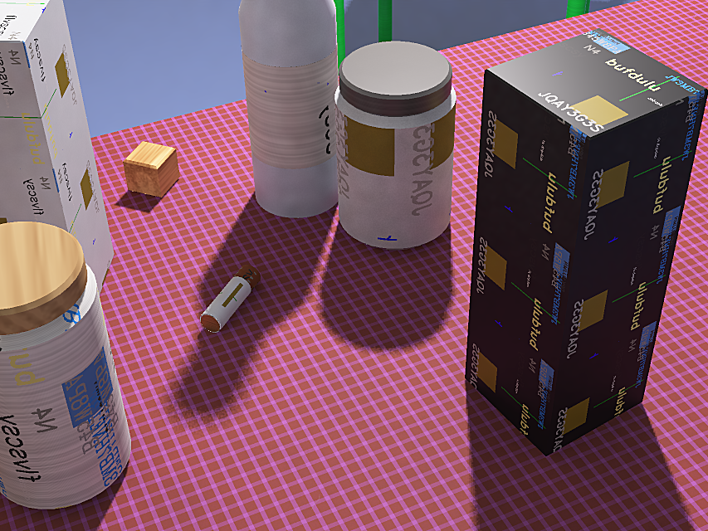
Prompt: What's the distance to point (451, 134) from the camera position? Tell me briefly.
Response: It's 68 centimetres away.

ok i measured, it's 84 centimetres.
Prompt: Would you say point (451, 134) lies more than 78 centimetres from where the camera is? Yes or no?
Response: yes

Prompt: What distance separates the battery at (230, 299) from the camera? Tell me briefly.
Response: Depth: 82 centimetres.

